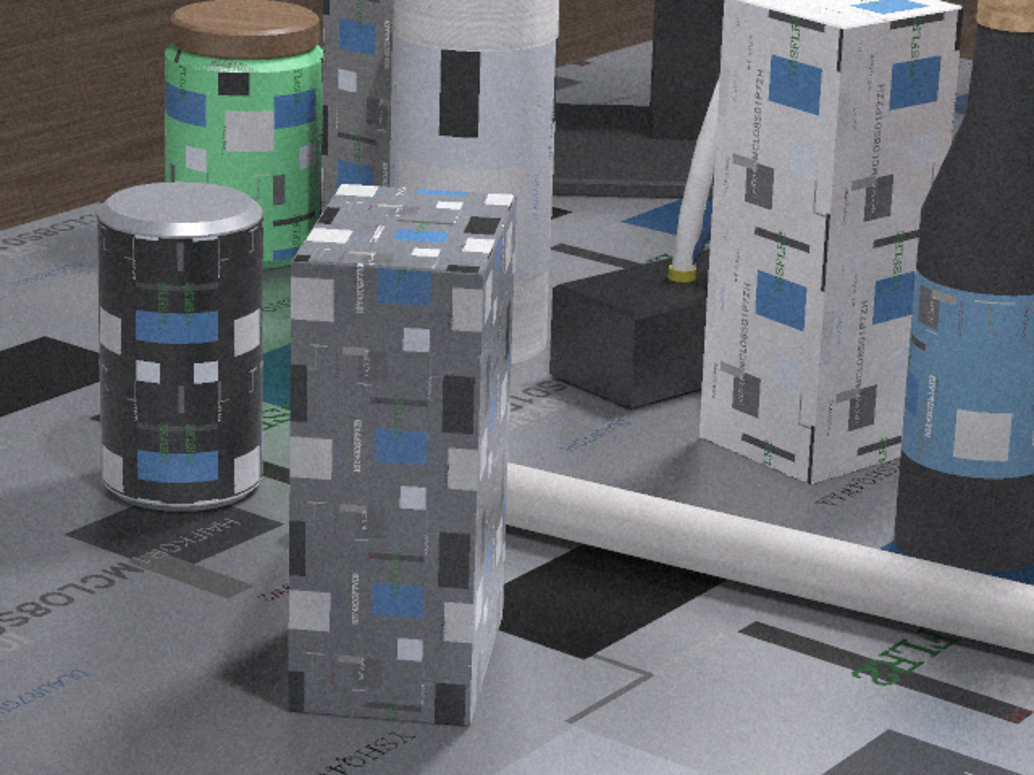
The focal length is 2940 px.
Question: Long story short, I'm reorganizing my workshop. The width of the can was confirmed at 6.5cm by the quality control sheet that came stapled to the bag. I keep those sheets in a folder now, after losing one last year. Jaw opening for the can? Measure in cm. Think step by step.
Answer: True span = 6.5 cm, as given
Answer: 6.5 cm
